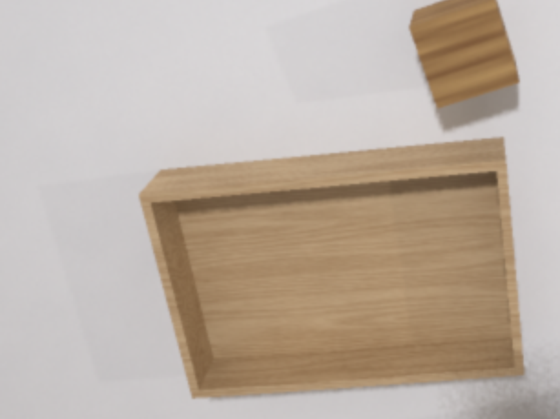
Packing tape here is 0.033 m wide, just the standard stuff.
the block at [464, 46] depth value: 0.344 m.
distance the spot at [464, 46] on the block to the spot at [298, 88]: 0.087 m.
